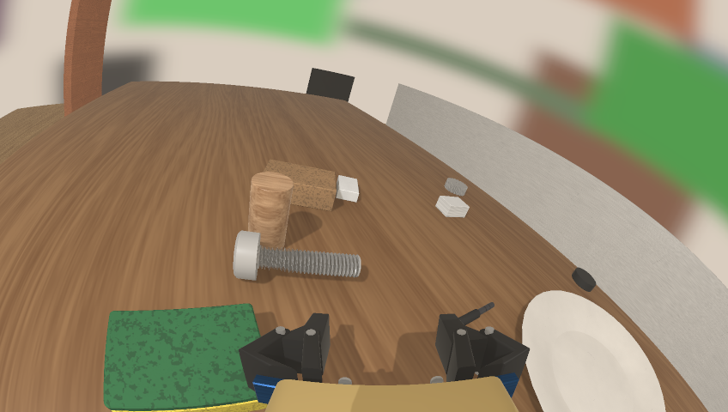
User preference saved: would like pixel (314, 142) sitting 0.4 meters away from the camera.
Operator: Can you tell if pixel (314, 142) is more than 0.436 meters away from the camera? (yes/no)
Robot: yes
